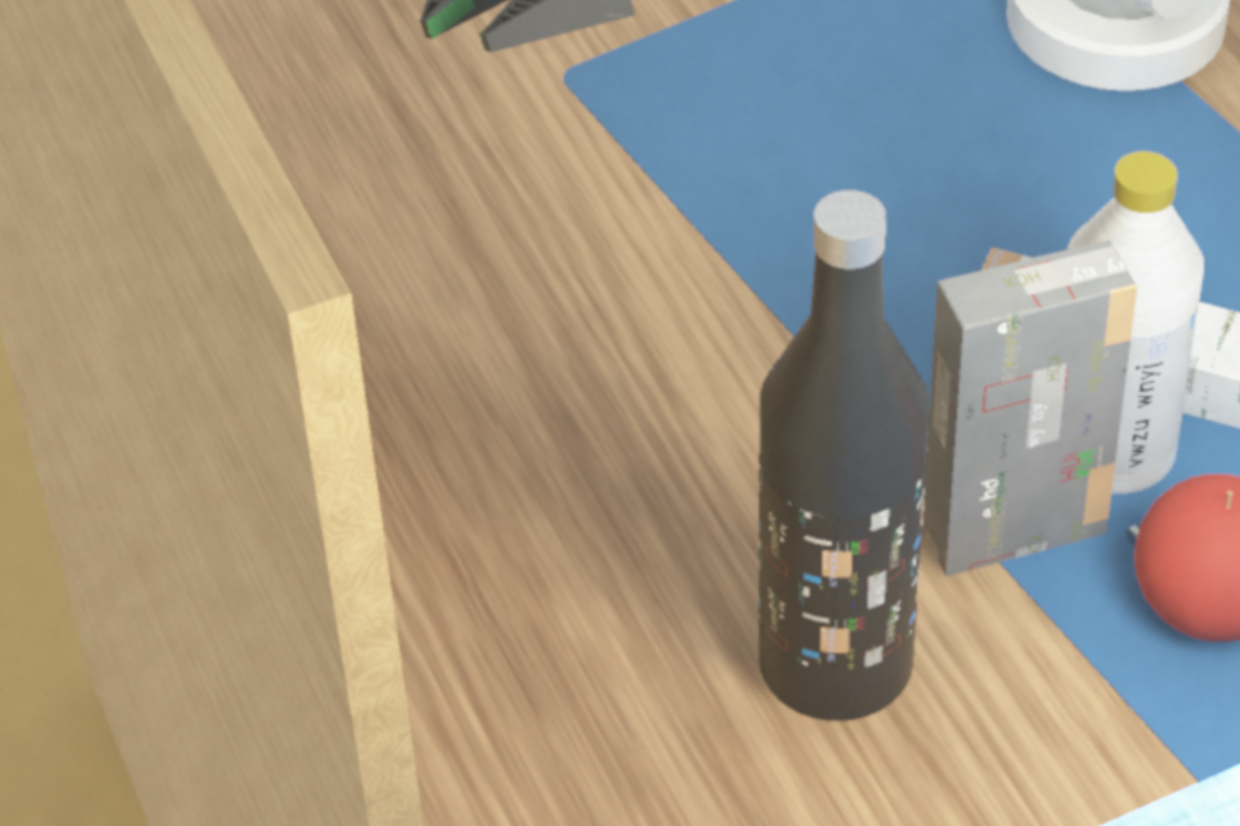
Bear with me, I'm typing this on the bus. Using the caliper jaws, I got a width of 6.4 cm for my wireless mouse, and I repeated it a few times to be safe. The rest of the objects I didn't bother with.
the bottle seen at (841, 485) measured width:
7 cm.
